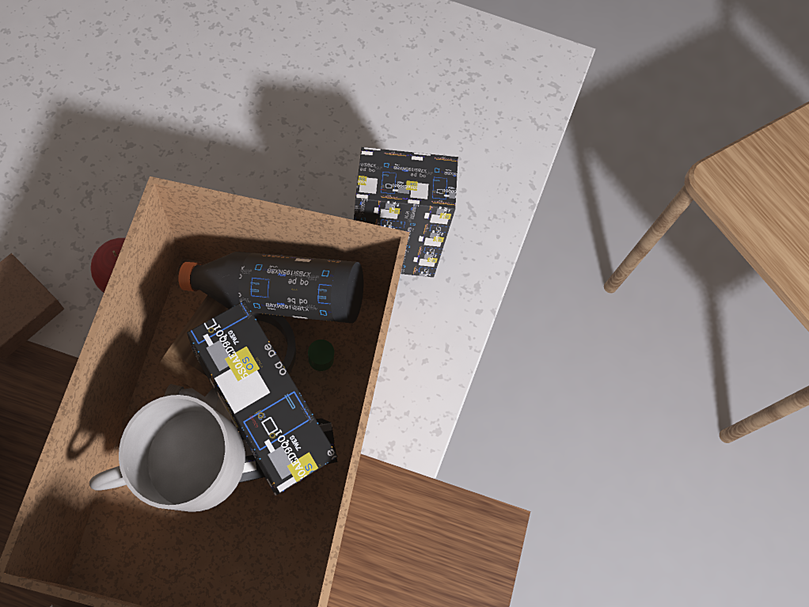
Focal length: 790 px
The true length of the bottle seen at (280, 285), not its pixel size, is 7.6 inches.
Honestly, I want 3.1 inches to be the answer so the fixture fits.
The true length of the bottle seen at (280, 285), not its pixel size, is 7.6 inches.
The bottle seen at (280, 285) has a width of 2.3 inches.
